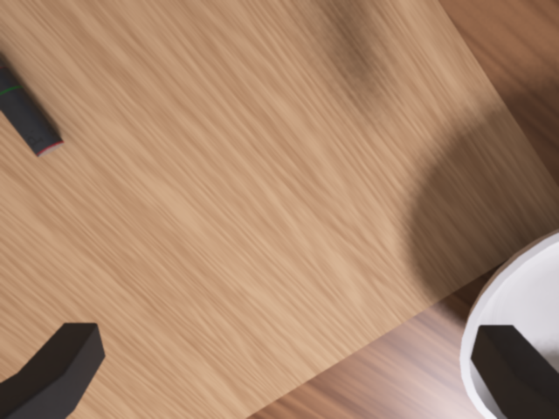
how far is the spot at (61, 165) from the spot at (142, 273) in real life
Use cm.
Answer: 5.3
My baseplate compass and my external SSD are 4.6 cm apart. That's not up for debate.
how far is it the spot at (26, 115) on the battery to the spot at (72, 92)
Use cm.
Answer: 1.7
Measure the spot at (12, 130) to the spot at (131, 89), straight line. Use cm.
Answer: 4.9
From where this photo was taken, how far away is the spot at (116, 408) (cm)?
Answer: 18.9
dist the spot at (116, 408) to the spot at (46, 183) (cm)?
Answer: 11.5
